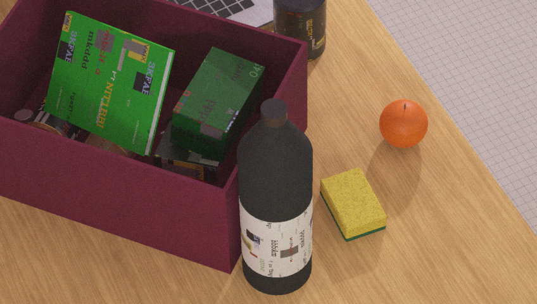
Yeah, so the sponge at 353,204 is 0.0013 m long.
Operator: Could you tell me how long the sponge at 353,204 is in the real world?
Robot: I think there's been a mix-up: it looks like 0.1 m, not 0.0013 m.
